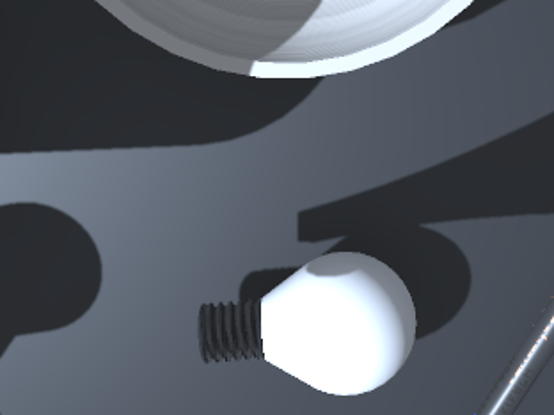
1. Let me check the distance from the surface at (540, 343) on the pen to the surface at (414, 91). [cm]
approx. 6.9 centimetres
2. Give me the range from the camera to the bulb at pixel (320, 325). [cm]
approx. 17.3 centimetres
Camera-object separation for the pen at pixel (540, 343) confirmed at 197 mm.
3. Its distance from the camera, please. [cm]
19.7 centimetres
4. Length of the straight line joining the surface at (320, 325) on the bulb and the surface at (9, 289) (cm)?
approx. 8.1 centimetres
